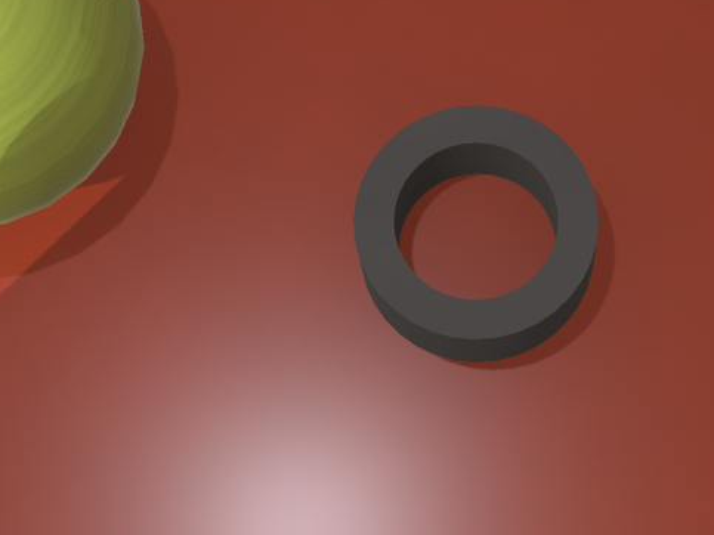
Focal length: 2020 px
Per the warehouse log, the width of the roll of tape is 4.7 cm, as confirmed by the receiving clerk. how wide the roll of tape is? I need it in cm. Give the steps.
Actual size ~ 4.7 cm, as given
So the width is 4.7 cm.
